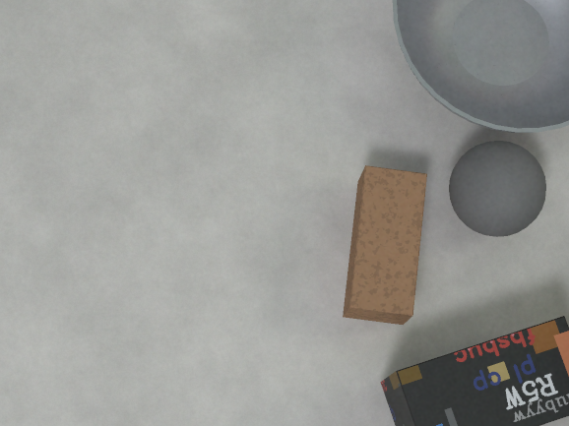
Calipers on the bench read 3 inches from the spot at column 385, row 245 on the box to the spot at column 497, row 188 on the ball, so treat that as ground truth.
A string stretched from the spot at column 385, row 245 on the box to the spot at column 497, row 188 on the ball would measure 3 inches.
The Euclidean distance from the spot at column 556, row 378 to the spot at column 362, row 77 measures 9 inches.
